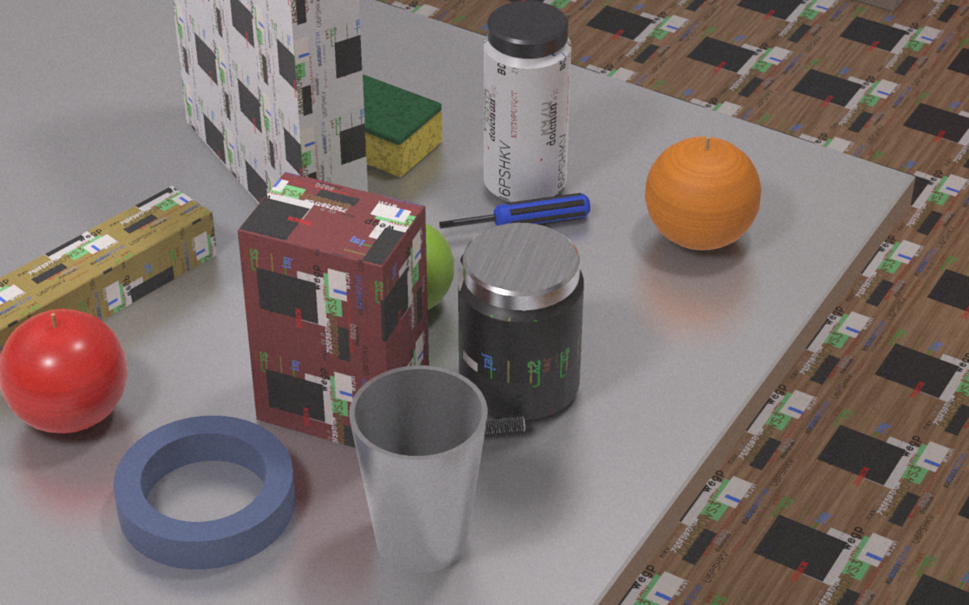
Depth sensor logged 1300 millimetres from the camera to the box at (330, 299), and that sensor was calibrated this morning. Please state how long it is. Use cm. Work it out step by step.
Distance ≈ 130.0 cm (as stated)
Opposite edges: (330, 183), (336, 441)
Span in pixels = √((336 − 330)² + (441 − 183)²) = 258 px
Focal length ≈ 1970 px
Real span = distance × span in pixels / focal length = 130.0 × 258 / 1970 = 17.0 cm
